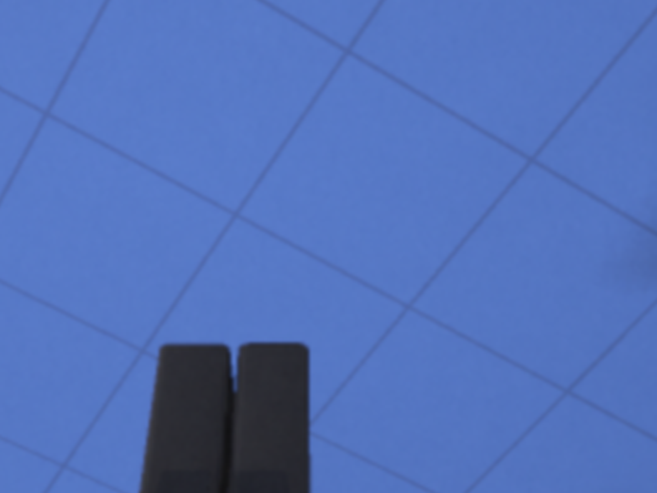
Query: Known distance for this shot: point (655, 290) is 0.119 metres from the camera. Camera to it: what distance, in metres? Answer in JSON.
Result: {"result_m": 0.119}
